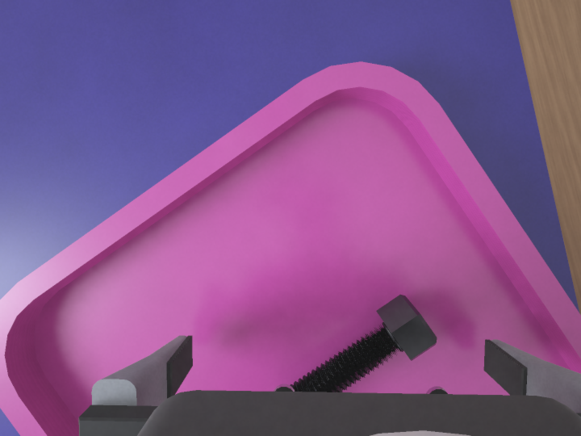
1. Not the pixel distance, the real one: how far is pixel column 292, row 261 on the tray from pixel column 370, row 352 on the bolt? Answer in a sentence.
Measured point to point, pixel column 292, row 261 on the tray and pixel column 370, row 352 on the bolt are 0.041 m apart.
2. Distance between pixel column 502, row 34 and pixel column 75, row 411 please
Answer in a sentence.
The 3D distance between pixel column 502, row 34 and pixel column 75, row 411 comes to 0.213 m.
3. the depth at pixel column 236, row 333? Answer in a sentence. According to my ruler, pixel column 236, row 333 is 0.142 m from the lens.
Along the camera's viewing axis, pixel column 236, row 333 is 0.142 m out.
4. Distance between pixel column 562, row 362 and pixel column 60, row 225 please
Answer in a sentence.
The 3D distance between pixel column 562, row 362 and pixel column 60, row 225 comes to 0.196 m.
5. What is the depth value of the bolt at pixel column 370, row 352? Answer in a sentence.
The distance from the camera to the bolt at pixel column 370, row 352 is 0.128 m.
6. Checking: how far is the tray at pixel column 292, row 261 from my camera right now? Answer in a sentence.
The camera is separated from the tray at pixel column 292, row 261 by 0.14 m.
